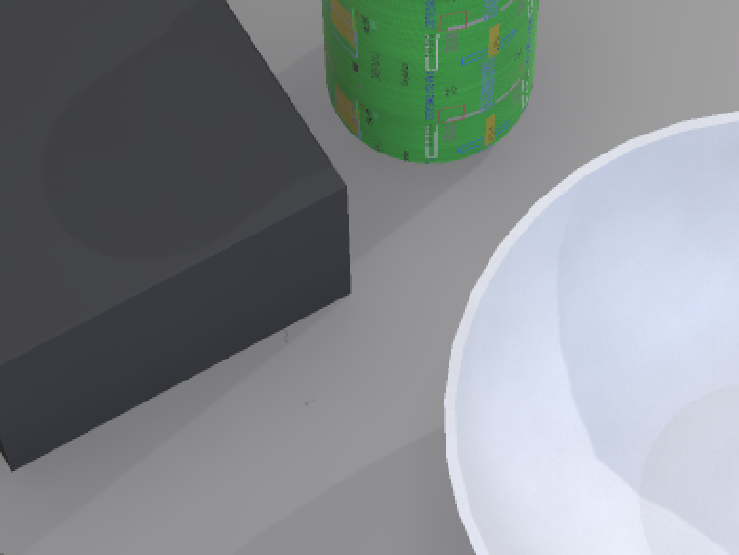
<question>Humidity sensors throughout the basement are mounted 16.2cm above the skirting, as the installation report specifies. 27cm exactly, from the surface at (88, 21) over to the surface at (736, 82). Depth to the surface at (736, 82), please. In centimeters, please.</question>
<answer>Roughly 116cm</answer>
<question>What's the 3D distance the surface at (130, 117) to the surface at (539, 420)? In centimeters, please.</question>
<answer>Roughly 18.9cm</answer>
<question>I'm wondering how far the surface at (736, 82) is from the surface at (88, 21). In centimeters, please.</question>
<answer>27cm</answer>
